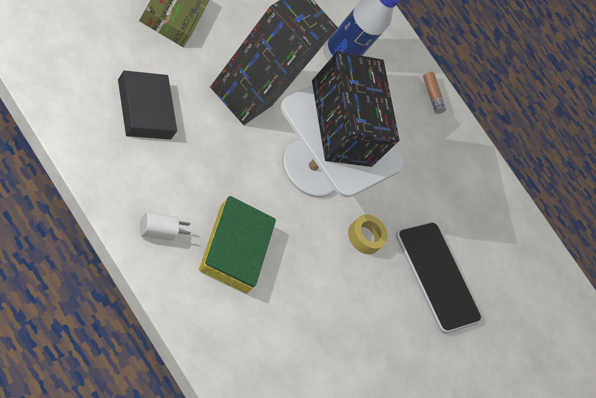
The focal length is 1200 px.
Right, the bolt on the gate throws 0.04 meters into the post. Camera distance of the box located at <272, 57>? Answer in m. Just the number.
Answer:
1.55
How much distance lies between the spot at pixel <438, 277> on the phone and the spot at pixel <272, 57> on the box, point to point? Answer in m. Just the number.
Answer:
0.39
